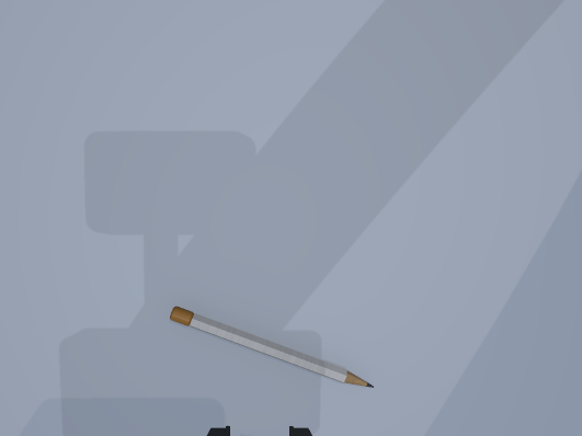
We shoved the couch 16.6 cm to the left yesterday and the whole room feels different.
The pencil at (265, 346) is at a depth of 24.3 cm.
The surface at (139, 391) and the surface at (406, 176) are 17.6 cm apart.
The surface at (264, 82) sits 23.3 cm from the camera.
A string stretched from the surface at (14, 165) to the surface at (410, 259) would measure 20.4 cm.
